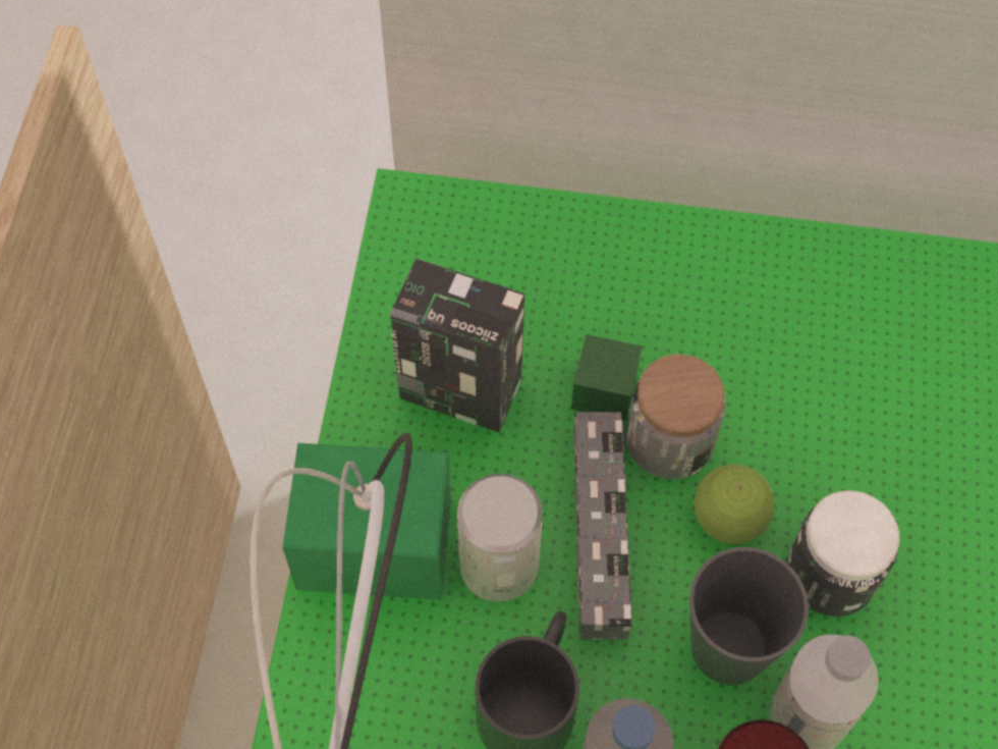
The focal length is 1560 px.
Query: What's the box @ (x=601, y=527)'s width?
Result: 4.1 cm
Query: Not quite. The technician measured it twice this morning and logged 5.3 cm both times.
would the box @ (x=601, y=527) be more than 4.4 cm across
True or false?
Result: True
